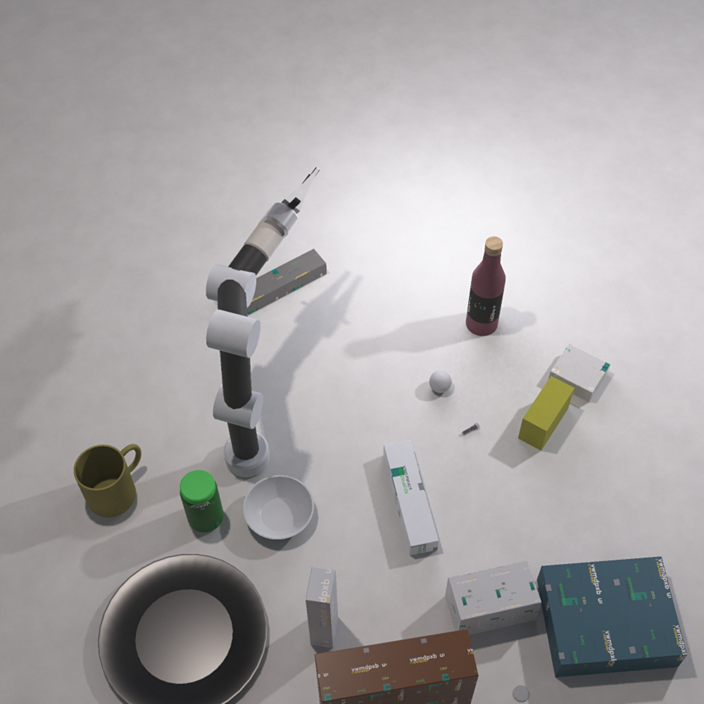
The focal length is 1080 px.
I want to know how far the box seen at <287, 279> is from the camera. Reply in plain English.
Estimated at 2.04m.
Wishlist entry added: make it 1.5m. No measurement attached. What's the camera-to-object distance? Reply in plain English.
Close to 2.04m.
